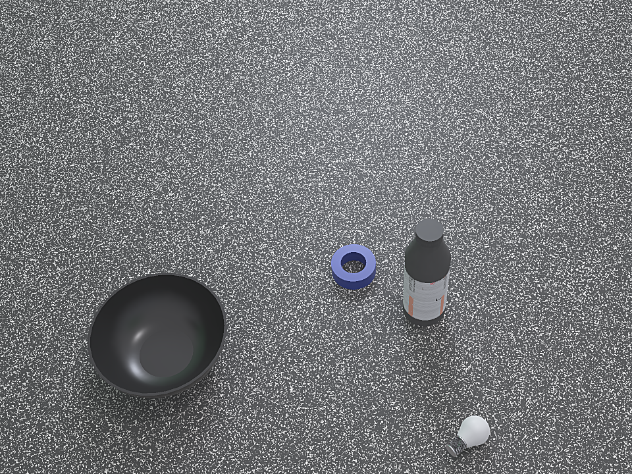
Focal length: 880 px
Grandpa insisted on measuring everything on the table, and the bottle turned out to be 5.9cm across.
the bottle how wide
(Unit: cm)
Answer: 5.9cm.
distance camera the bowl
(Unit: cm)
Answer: 125.6cm.
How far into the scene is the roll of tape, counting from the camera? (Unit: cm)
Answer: 130.4cm.
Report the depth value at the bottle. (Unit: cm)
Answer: 113.4cm.
